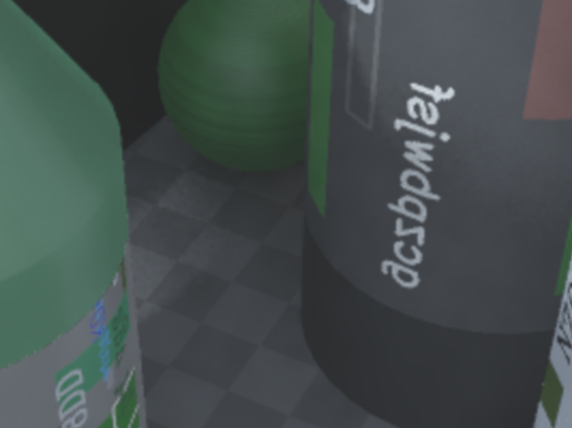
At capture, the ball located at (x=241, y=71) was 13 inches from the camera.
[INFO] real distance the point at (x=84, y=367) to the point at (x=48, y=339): 0.5 inches
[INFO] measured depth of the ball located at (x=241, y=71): 13 inches
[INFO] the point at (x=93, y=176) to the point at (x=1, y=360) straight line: 1.1 inches
